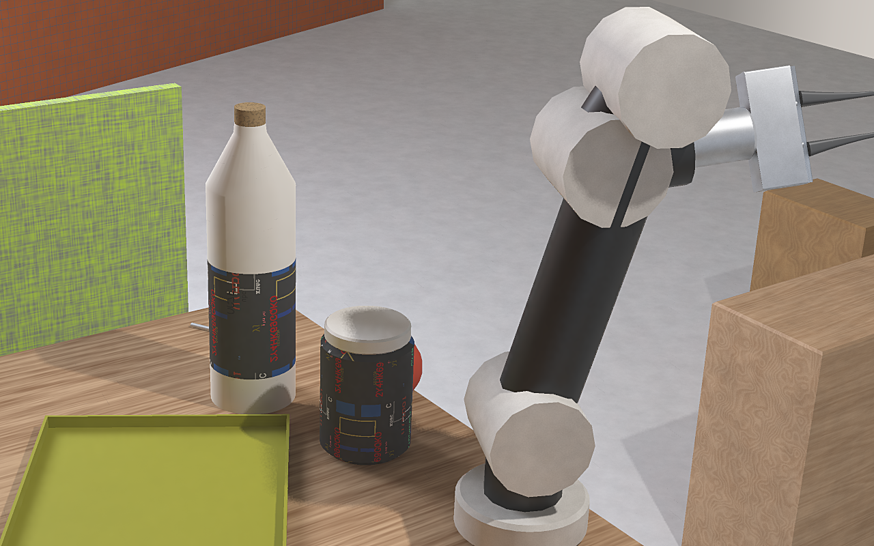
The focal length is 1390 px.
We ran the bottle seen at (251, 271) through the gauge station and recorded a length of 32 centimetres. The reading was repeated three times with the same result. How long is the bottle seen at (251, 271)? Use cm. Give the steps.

True size ≈ 32.0 cm (as stated)
There's nothing to calculate: the length is 32.0 cm.
